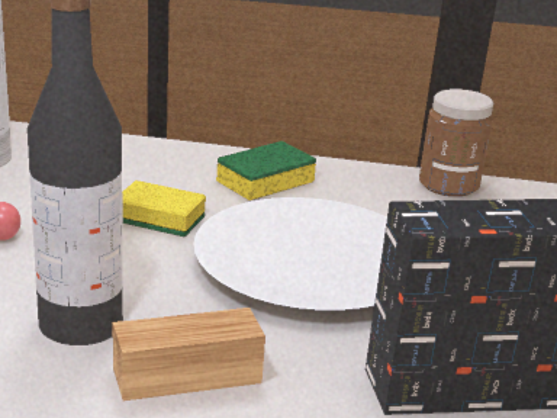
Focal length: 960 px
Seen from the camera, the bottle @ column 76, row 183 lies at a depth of 75cm.
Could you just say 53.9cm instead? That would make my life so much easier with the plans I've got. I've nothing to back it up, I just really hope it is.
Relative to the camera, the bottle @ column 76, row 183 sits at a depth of 75cm.
